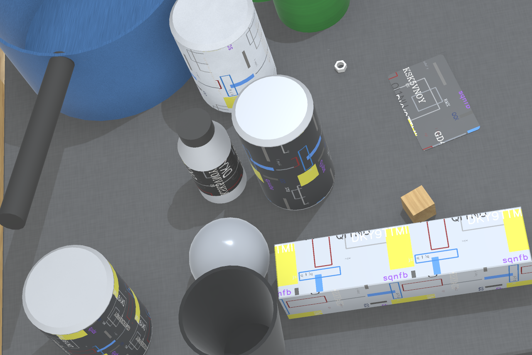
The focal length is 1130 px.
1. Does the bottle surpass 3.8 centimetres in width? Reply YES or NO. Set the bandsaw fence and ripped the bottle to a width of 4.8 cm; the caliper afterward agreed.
YES
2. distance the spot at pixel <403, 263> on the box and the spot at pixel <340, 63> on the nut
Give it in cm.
about 26.2 centimetres
